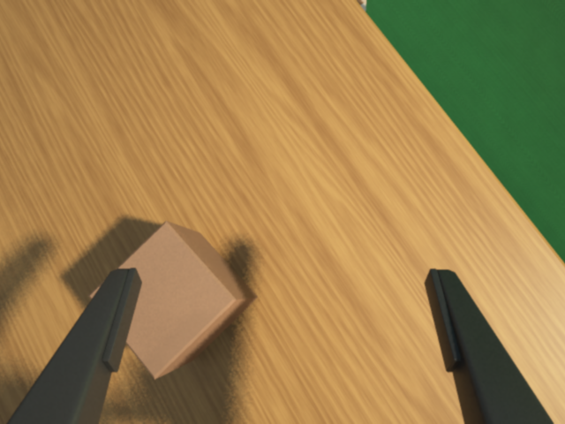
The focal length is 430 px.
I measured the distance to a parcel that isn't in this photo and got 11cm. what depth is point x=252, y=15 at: ~25.9cm
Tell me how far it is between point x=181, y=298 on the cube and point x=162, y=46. ~16cm
